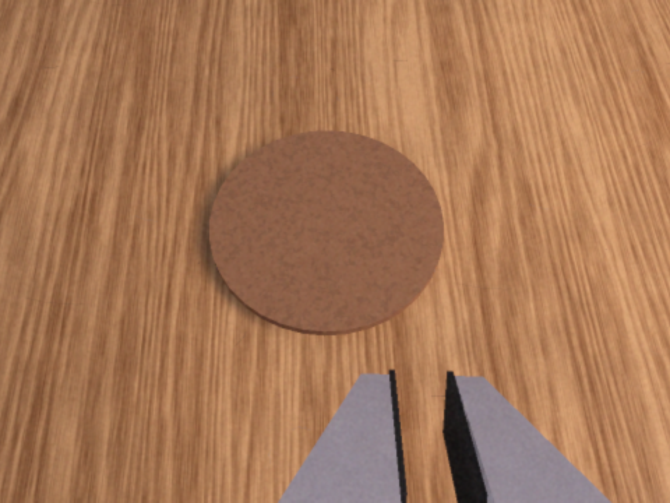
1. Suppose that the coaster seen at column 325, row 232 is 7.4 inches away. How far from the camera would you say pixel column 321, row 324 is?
6.9 inches
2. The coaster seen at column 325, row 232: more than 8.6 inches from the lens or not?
nope
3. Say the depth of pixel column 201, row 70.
8.7 inches
